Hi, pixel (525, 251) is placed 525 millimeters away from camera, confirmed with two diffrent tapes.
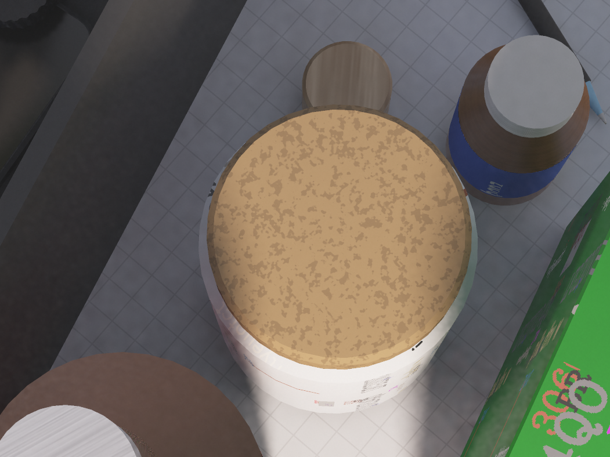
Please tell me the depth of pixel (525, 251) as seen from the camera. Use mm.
525 millimeters
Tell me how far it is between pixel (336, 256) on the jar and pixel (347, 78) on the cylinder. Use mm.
approximately 104 millimeters
